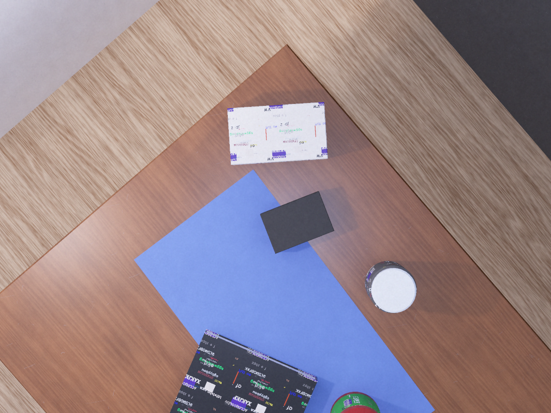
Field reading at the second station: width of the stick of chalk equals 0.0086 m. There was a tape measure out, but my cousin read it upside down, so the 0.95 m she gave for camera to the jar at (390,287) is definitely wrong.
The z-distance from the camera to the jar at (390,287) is 1.59 m.
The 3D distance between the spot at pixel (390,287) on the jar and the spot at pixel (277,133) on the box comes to 0.24 m.
